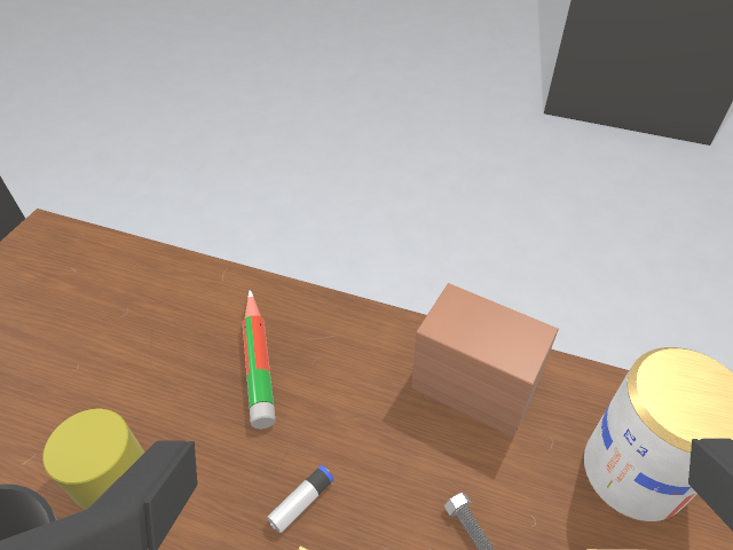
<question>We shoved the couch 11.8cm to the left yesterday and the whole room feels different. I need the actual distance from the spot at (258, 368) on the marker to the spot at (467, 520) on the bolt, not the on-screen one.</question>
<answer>Roughly 19.4cm</answer>
